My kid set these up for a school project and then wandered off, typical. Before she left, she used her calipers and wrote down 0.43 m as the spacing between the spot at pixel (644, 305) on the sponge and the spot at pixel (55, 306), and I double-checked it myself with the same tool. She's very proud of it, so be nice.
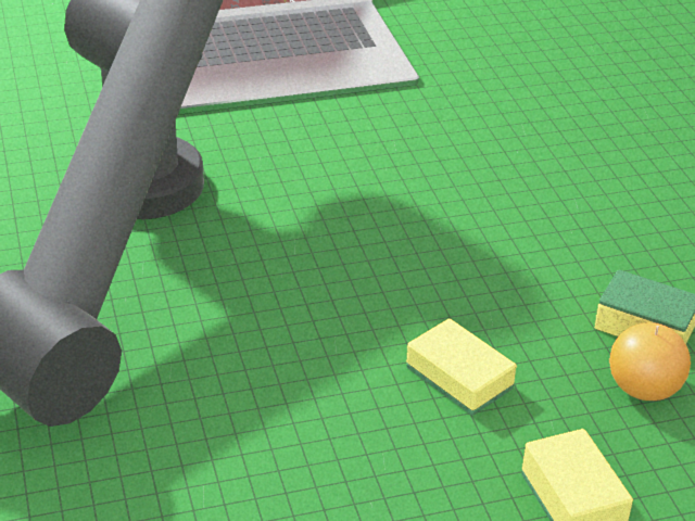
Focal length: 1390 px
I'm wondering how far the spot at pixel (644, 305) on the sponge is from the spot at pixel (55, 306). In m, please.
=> It comes to 0.43 m.
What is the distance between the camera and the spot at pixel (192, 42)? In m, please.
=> That's 1.03 m.
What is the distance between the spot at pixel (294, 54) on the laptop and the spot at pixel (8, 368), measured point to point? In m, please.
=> 0.56 m
